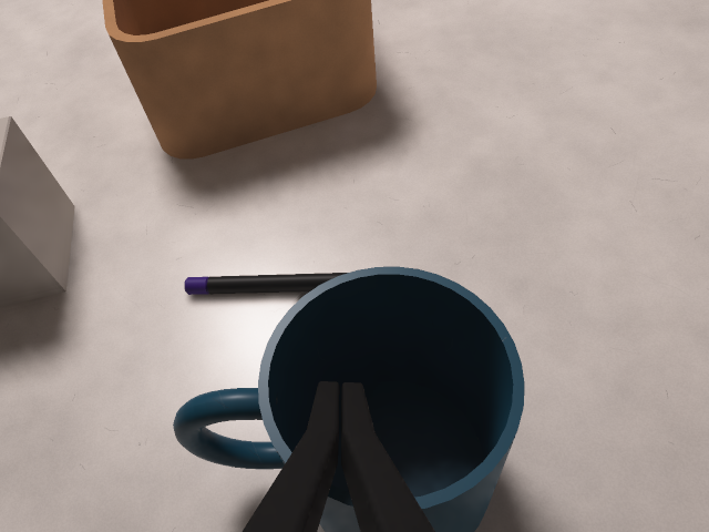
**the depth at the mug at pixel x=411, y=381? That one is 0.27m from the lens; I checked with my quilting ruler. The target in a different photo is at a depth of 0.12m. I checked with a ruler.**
0.27m.

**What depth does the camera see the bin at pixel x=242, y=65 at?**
About 0.34m.

